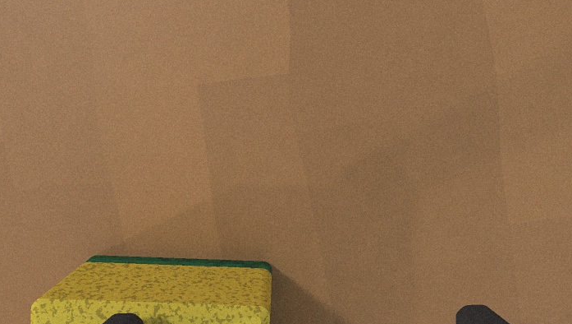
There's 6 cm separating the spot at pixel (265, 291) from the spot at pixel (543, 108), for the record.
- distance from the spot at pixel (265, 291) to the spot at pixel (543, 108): 6 cm
